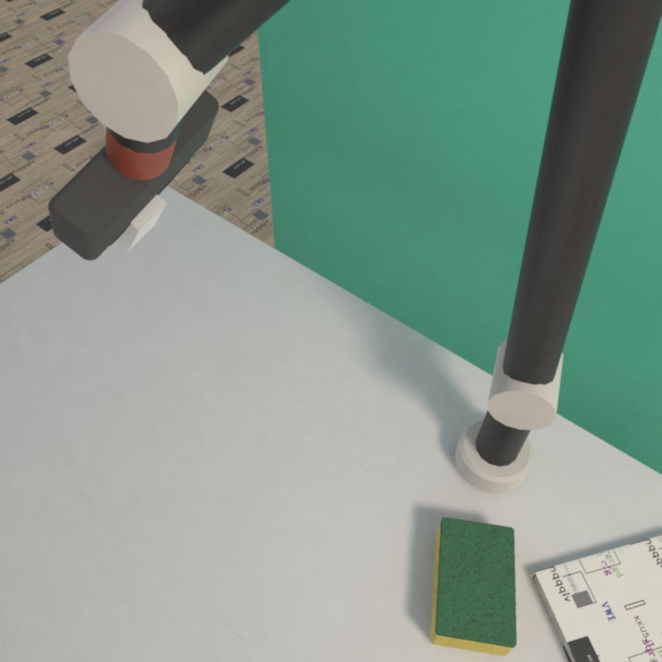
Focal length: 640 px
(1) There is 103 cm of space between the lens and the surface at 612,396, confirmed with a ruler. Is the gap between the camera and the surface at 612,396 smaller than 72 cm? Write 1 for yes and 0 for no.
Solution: 0
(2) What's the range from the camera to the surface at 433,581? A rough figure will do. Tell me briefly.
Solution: 61 cm.
